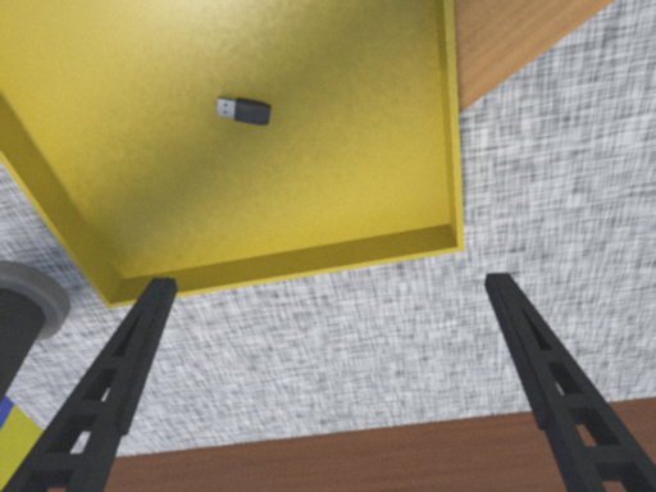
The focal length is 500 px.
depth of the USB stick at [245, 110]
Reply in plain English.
It's 0.337 meters away.
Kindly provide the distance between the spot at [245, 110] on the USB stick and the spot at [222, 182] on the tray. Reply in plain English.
Around 0.069 meters.
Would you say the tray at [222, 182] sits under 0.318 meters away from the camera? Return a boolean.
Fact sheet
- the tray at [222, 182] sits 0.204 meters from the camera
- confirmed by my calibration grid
true
